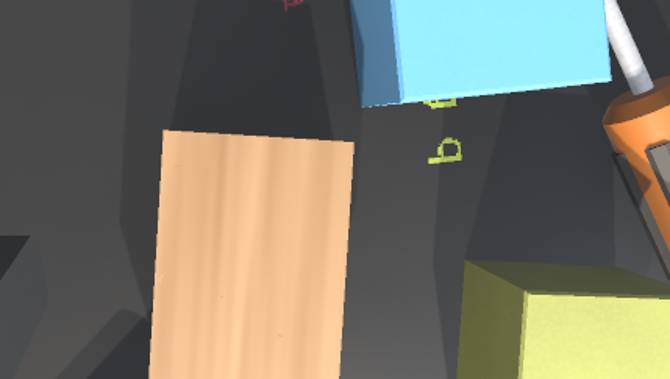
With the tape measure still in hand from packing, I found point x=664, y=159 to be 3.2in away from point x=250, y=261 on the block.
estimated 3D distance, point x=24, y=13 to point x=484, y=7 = 3.4in
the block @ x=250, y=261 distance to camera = 5.6in
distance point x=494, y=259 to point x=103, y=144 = 3.3in
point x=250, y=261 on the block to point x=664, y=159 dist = 3.2in
